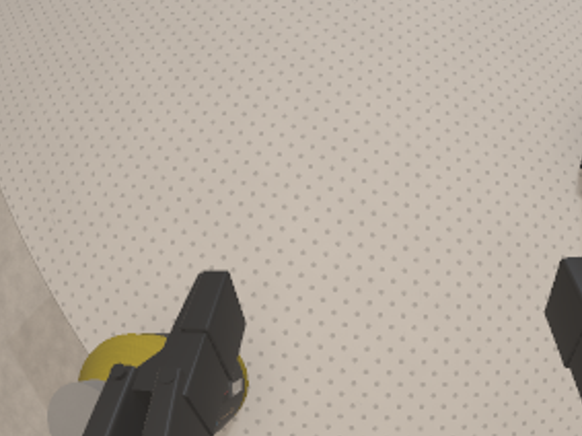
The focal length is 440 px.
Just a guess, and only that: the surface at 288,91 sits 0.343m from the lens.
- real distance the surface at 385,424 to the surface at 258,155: 0.207m
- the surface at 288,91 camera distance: 0.326m
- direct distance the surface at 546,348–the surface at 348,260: 0.158m
